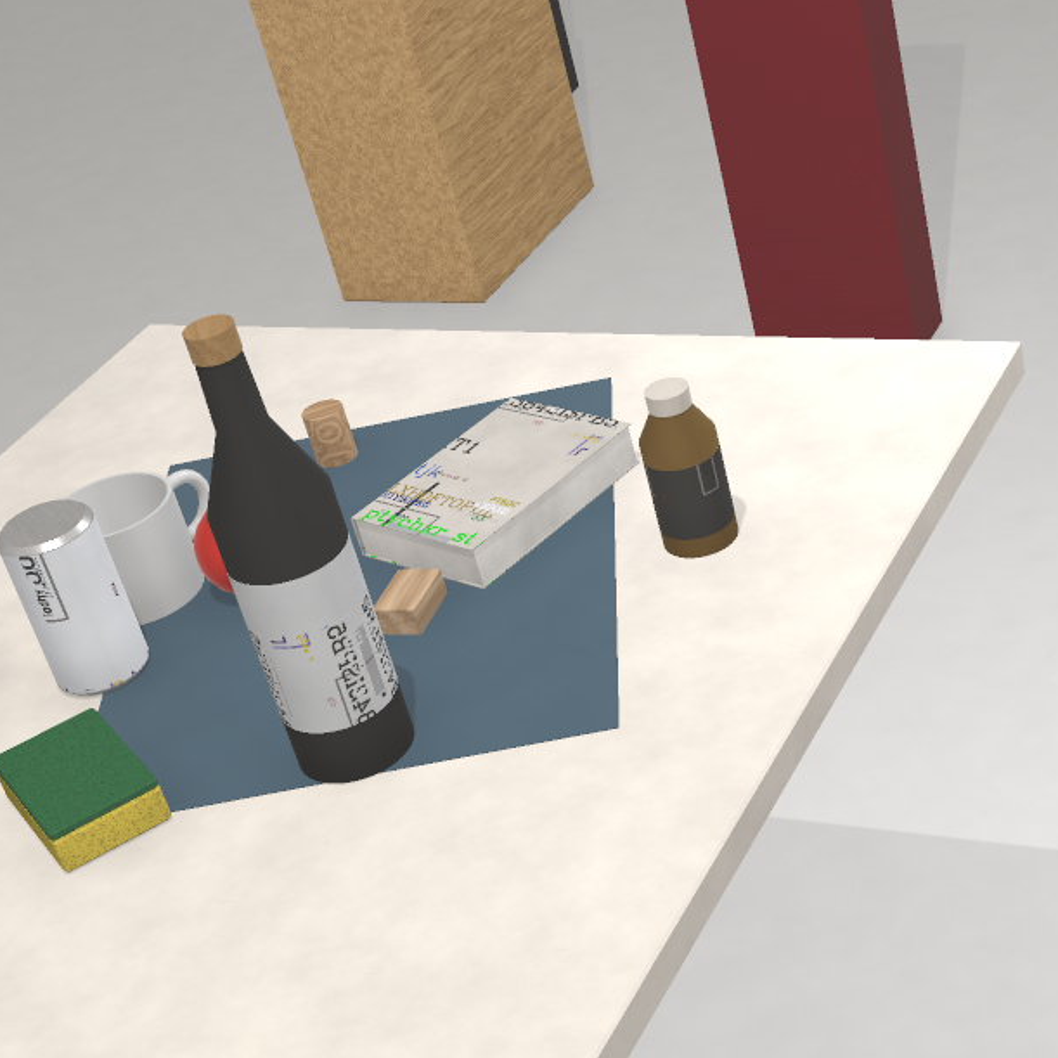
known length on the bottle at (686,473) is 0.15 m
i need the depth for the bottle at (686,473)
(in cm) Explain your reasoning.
Real span ≈ 15.0 cm (as stated)
Edges: (664, 380), (704, 554)
Span in pixels = √((704 − 664)² + (554 − 380)²) = 179 px
Focal length ≈ 2360 px
Depth = focal length × real span / span in pixels = 2360 × 15.0 / 179 = 197.8 cm
